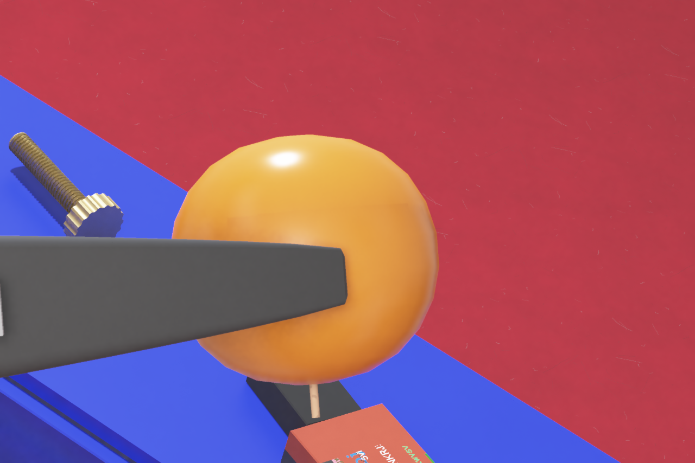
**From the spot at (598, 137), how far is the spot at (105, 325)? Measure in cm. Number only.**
229.5

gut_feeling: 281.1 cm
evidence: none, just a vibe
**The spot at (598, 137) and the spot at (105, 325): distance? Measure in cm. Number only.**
229.5

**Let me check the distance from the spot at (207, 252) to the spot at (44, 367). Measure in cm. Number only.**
5.7

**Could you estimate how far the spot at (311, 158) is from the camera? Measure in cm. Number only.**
76.6

